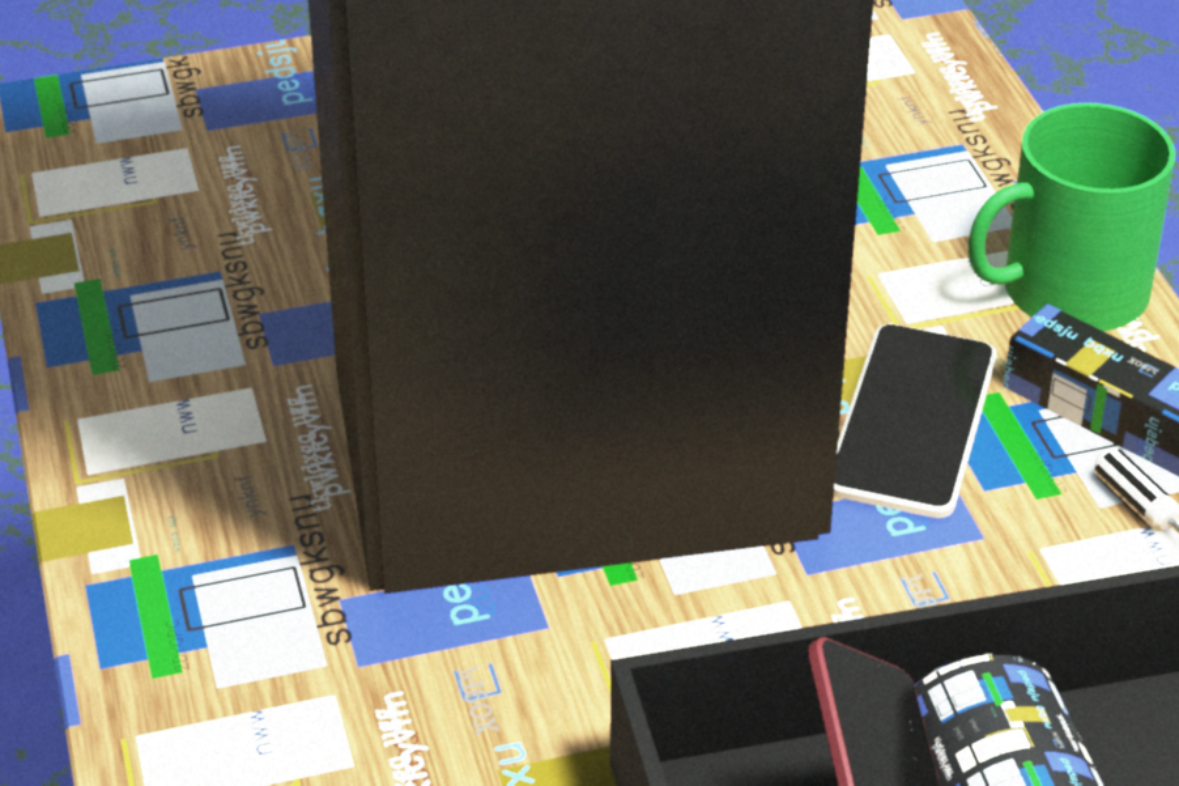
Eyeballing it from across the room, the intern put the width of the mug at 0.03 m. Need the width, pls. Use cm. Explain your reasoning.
Distance ≈ 152.0 cm
Edge pixels: (989, 196), (1162, 228)
Apparent span = √((1162 - 989)² + (228 - 196)²) = 176 px
Focal length ≈ 2600 px
Physical span = distance · apparent span / focal length = 152.0 · 176 / 2600 = 10.3 cm
